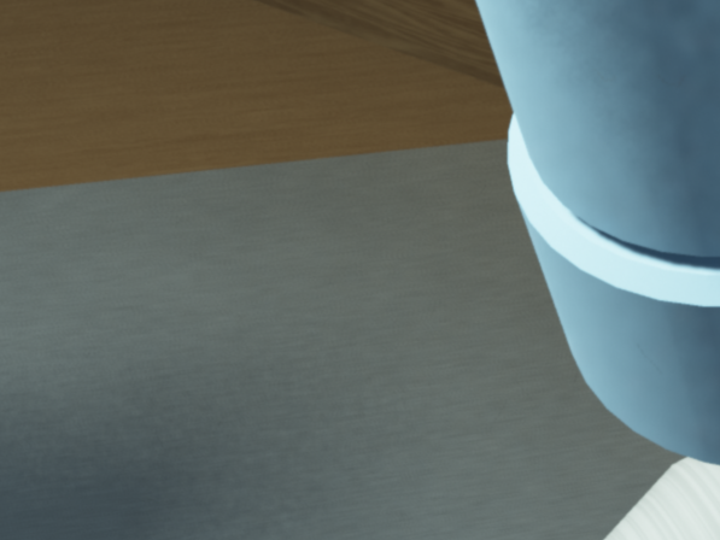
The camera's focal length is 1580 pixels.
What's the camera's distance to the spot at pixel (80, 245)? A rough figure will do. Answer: 0.8 m
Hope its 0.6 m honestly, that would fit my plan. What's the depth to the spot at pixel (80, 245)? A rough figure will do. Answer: 0.8 m
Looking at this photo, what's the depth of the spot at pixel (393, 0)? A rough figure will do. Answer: 2.8 m
